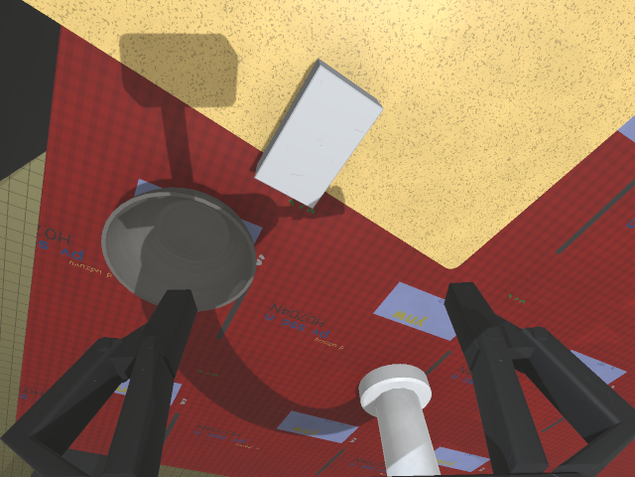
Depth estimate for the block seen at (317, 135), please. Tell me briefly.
Measured from the camera, the block seen at (317, 135) is 25.2 centimeters away.

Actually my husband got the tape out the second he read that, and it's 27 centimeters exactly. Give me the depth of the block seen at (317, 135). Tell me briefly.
The distance from the camera to the block seen at (317, 135) is 27 centimeters.

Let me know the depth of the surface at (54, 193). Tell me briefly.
The surface at (54, 193) sits 32.2 centimeters from the camera.

